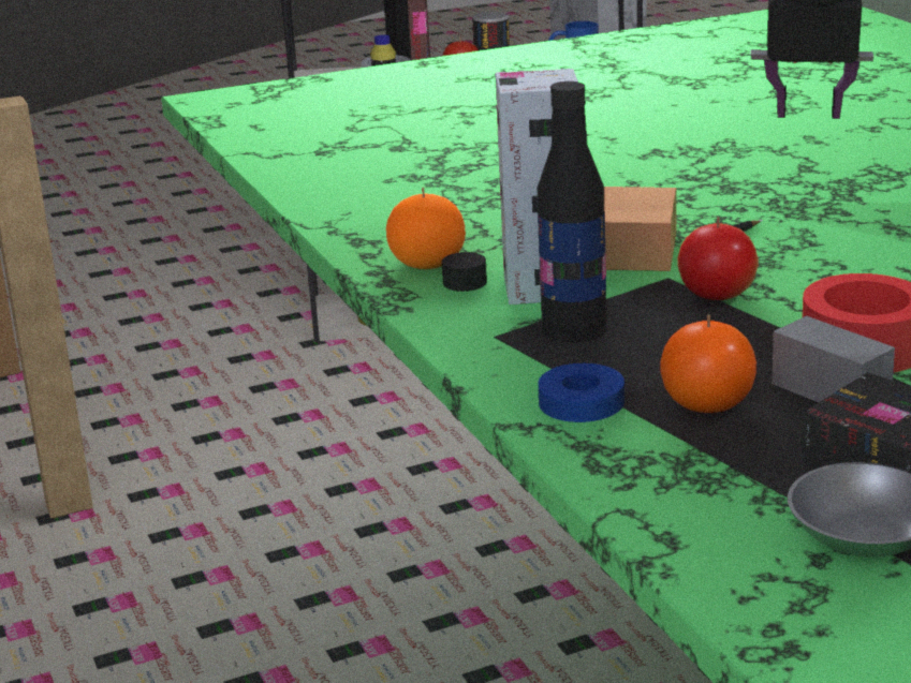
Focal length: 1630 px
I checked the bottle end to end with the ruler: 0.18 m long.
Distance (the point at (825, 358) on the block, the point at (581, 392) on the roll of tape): 0.15 m
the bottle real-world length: 0.18 m
